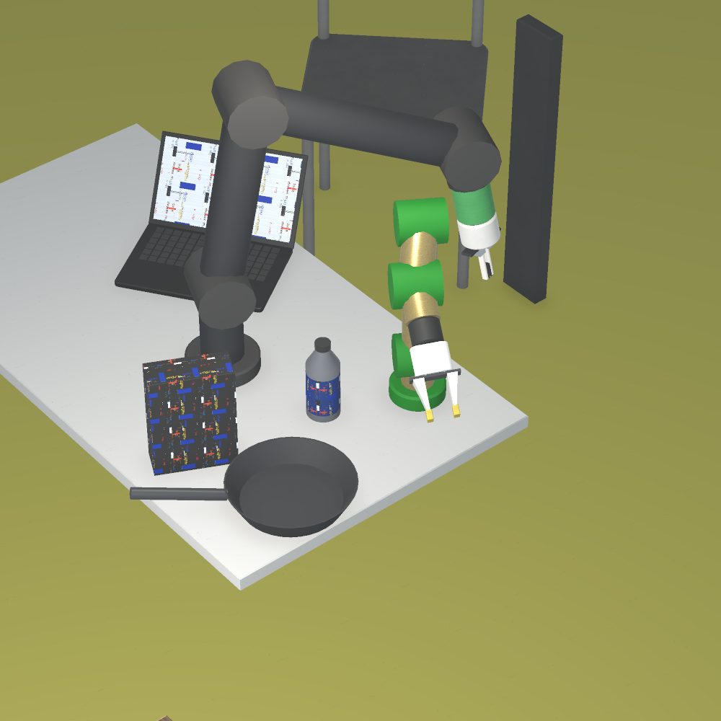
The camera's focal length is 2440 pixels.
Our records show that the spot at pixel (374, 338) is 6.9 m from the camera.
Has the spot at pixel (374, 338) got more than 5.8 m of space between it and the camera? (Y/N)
Y
